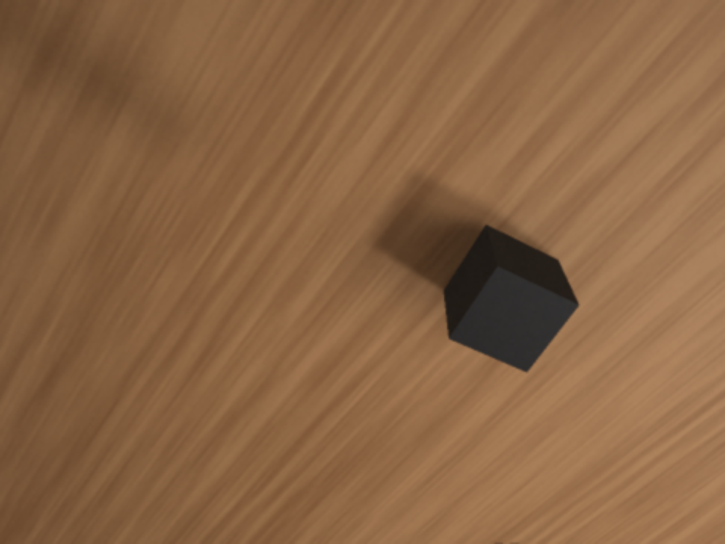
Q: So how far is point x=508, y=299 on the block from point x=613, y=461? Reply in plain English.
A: About 11.5 centimeters, straight-line.
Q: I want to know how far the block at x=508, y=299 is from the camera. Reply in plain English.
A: 17.7 centimeters from the camera.
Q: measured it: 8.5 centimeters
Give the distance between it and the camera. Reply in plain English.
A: That's 8.5 centimeters.
